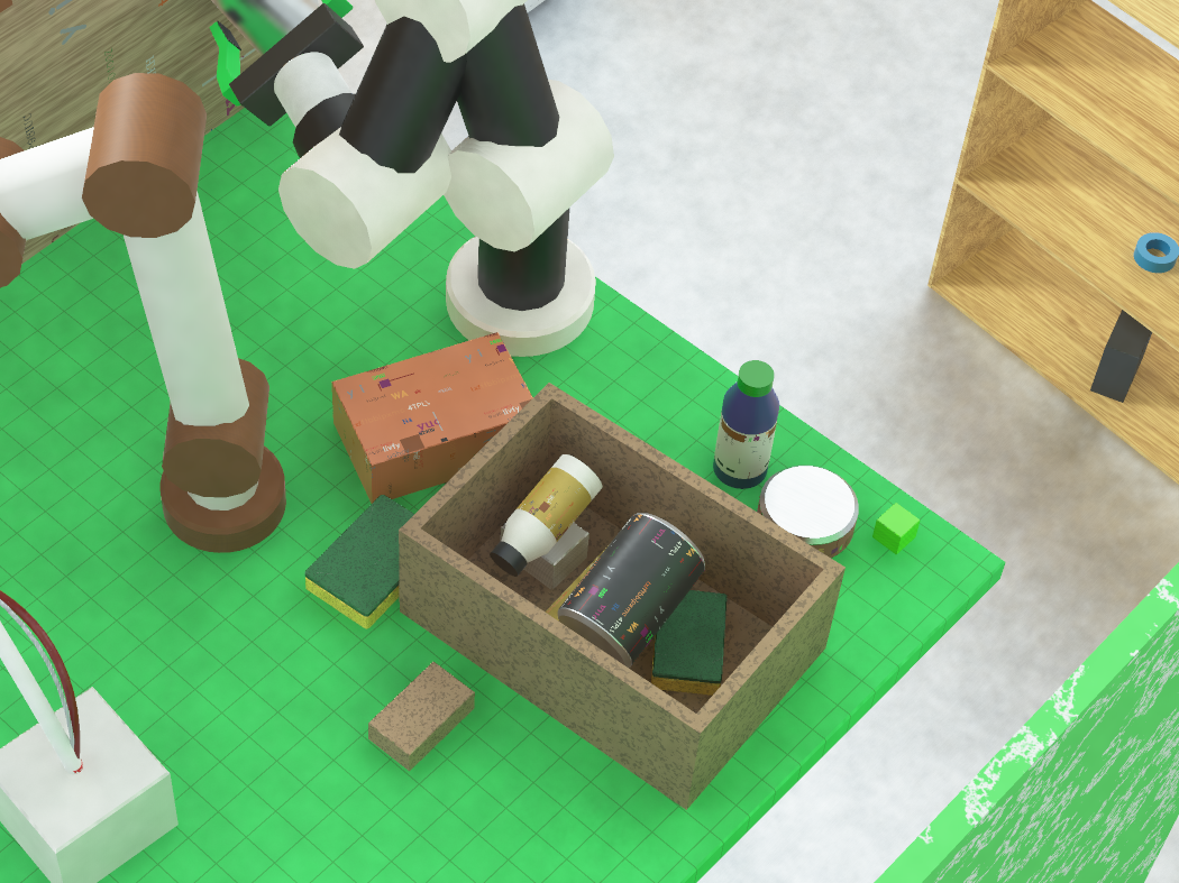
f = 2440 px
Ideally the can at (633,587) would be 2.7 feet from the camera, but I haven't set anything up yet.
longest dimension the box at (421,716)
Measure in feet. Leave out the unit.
0.3
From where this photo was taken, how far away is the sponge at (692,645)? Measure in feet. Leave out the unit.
6.6
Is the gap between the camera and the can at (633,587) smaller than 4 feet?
no
